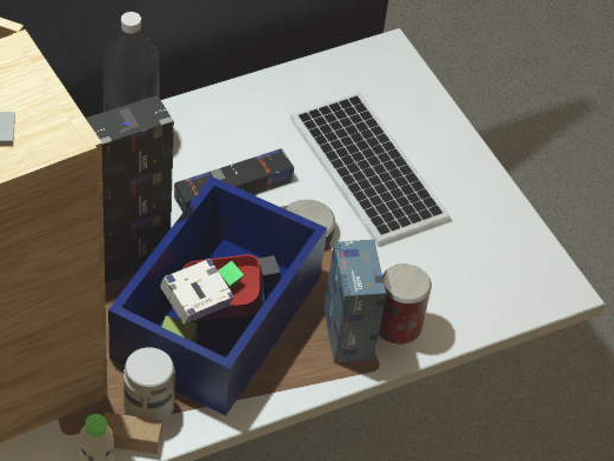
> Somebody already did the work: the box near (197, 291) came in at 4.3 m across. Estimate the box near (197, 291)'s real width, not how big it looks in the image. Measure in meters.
About 0.09 m, going by the photo. Is 4.3 m a typo?
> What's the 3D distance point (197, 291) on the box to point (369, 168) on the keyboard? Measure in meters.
0.45 m
